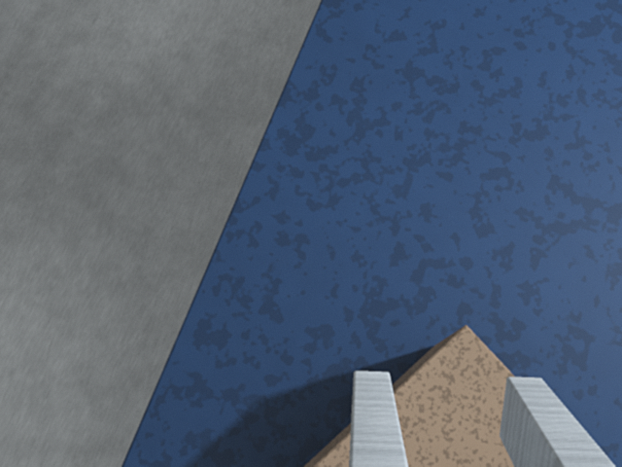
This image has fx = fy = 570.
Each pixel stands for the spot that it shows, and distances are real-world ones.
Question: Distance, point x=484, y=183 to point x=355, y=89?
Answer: 4.8 inches.

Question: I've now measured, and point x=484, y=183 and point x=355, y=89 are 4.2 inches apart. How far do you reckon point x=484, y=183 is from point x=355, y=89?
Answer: 4.2 inches.

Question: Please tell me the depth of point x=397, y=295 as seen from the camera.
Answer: 13.5 inches.

